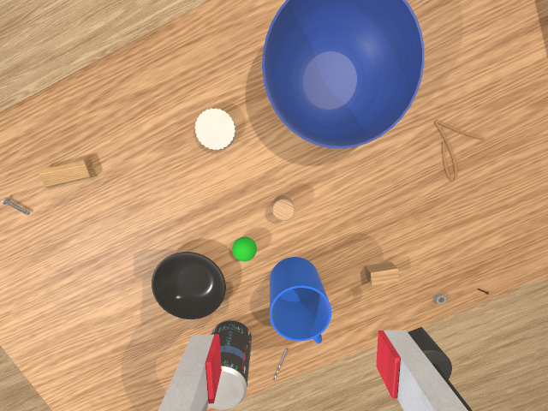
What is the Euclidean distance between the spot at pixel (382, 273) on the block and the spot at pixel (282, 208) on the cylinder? ~19.9 centimetres
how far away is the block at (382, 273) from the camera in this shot ~42.7 centimetres
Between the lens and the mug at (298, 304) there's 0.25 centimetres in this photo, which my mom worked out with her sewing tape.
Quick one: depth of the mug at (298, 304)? I think there's been a mix-up: it looks like 45.2 centimetres, not 0.25 centimetres.
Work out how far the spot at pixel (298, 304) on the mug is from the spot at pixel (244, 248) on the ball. ~14.6 centimetres
